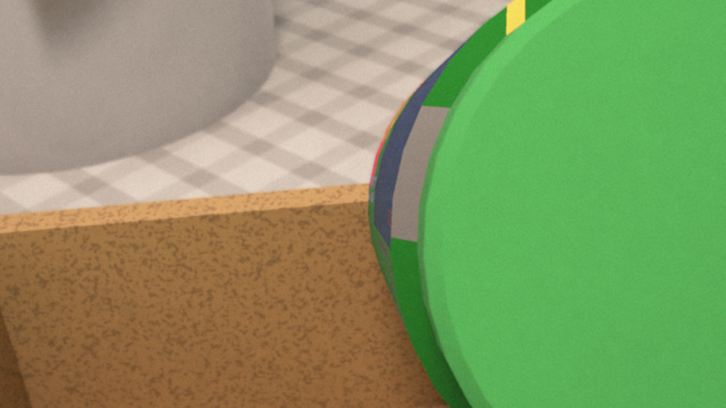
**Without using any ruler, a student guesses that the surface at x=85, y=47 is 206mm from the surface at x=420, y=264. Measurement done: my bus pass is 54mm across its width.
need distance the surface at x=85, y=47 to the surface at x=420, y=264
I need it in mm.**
~318mm

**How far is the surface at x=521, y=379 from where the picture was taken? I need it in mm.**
Looks like 134mm.

